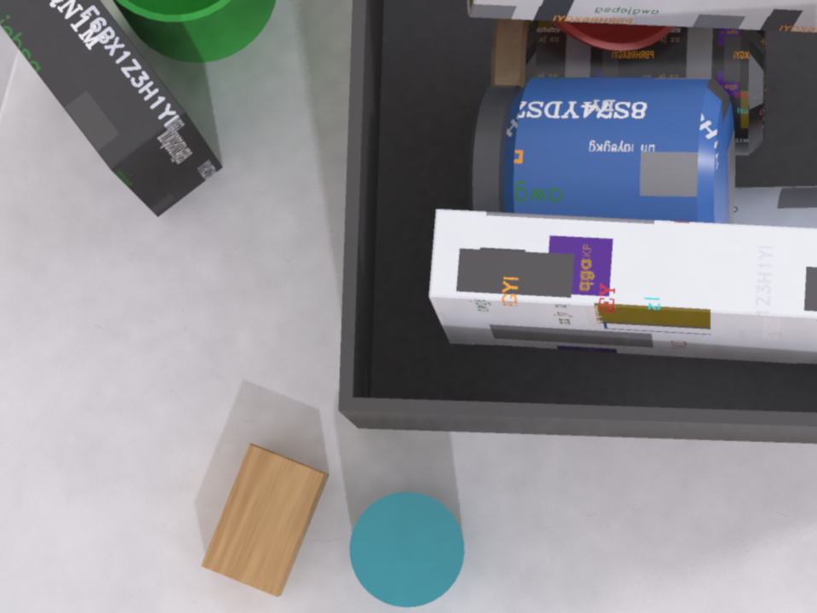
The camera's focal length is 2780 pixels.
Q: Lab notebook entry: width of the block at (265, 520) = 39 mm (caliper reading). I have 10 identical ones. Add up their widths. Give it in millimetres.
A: 390 mm
